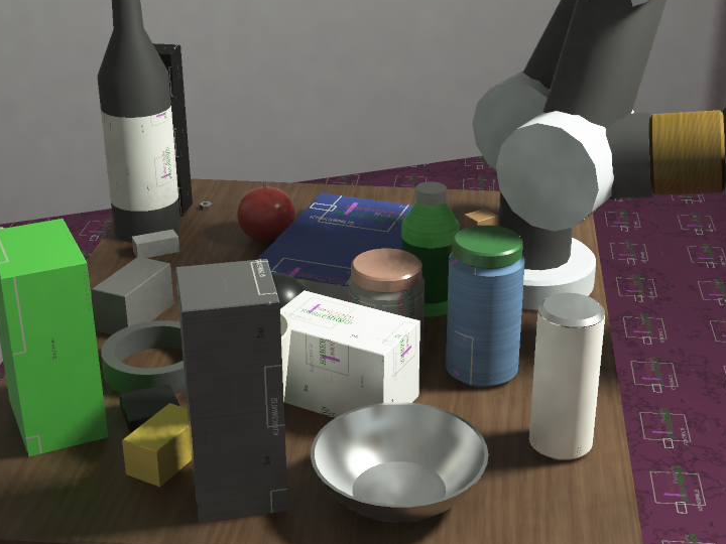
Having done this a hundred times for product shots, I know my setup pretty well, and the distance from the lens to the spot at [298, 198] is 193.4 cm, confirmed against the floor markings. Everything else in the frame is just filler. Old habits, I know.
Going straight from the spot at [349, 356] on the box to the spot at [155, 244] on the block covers 52.4 cm.
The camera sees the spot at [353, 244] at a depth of 170.4 cm.
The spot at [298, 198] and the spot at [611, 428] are 76.1 cm apart.
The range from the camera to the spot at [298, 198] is 193.4 cm.
